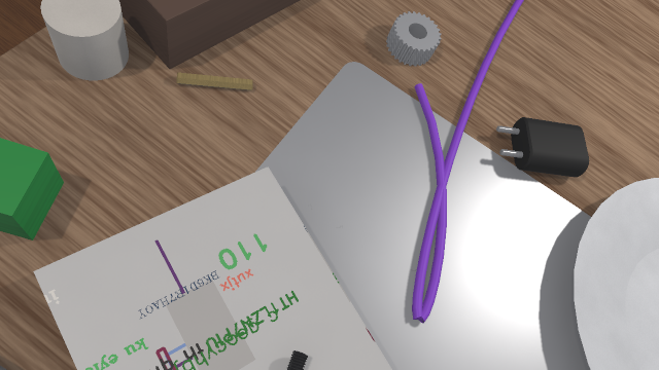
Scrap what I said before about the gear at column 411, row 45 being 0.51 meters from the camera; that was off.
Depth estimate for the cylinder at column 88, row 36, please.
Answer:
0.292 meters.
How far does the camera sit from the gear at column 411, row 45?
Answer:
0.376 meters.
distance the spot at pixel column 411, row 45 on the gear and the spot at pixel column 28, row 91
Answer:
0.251 meters.
